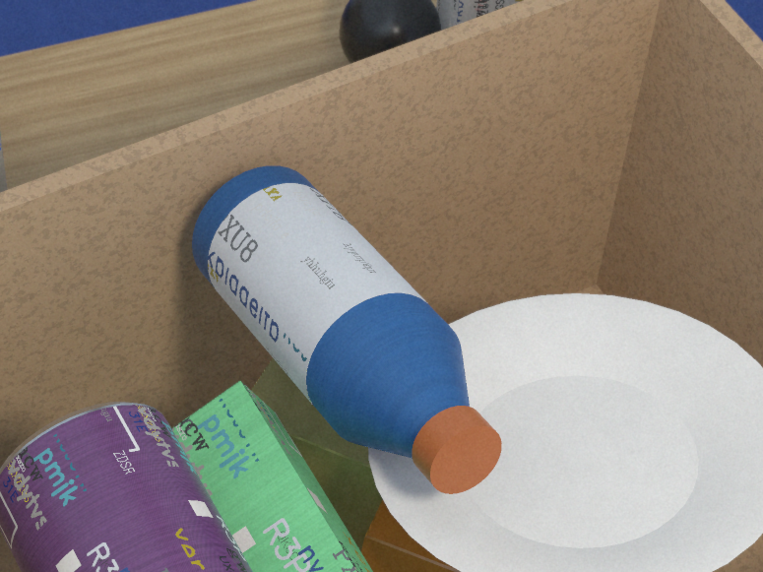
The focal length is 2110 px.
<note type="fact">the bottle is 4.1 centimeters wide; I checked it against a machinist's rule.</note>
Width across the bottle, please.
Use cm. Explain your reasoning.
Real size = 4.1 cm (given)
Answer: 4.1 cm
